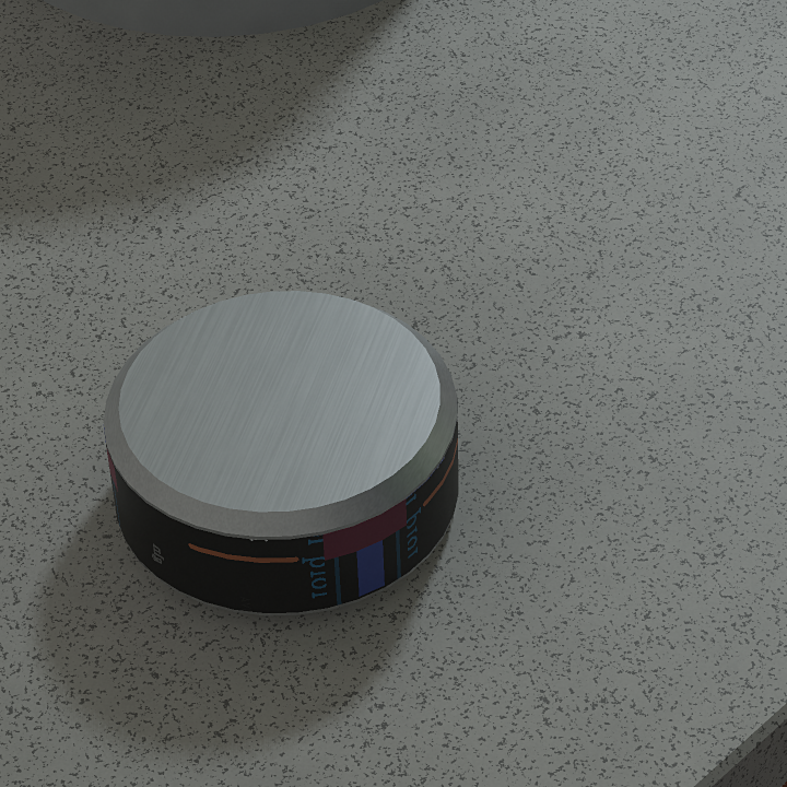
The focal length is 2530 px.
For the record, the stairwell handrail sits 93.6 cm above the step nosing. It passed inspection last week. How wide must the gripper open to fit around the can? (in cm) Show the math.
Distance from the camera ≈ 59.8 cm
Opposite edges: (109, 455), (457, 450)
Size in pixels = √((457 - 109)² + (455 - 450)²) = 348 px
Real size = distance from the camera × size in pixels / focal length = 59.8 × 348 / 2530 = 8.2 cm
